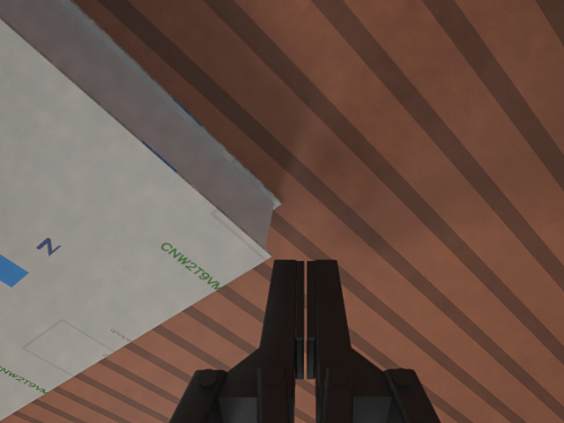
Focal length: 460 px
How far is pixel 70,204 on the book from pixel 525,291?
Around 15 centimeters.
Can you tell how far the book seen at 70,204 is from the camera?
Roughly 13 centimeters.
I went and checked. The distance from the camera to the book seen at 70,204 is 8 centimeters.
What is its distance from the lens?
Depth: 8 centimeters.
